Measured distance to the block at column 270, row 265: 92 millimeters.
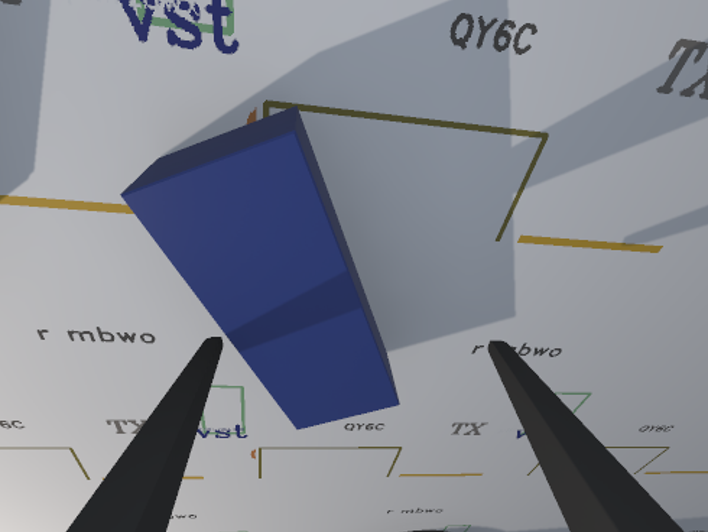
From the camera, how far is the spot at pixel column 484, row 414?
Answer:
roughly 202 millimeters
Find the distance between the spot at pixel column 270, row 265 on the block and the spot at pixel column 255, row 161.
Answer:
roughly 29 millimeters
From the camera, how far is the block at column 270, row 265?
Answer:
92 millimeters
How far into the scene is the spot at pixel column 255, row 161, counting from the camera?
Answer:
roughly 75 millimeters
